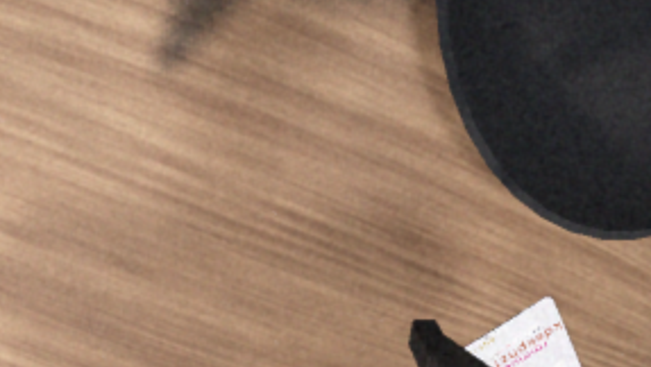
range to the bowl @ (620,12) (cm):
19.5
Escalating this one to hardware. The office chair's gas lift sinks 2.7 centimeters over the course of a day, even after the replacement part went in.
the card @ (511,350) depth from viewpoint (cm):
23.9
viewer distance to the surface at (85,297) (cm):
20.9
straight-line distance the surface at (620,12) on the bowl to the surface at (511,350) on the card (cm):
13.7
